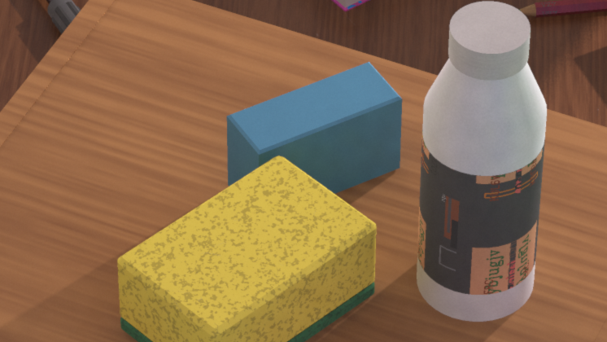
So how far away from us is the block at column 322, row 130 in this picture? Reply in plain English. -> The distance from the camera to the block at column 322, row 130 is 1283 millimeters.
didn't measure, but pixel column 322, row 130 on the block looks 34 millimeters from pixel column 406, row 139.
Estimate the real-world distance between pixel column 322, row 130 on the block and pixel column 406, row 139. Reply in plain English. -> The segment joining pixel column 322, row 130 on the block and pixel column 406, row 139 has a length of 64 millimeters.
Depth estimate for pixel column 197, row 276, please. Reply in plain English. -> The camera is separated from pixel column 197, row 276 by 1222 millimeters.
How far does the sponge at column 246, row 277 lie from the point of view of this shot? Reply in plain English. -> The depth of the sponge at column 246, row 277 is 1222 millimeters.
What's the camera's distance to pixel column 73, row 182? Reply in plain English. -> Along the camera's viewing axis, pixel column 73, row 182 is 1317 millimeters out.
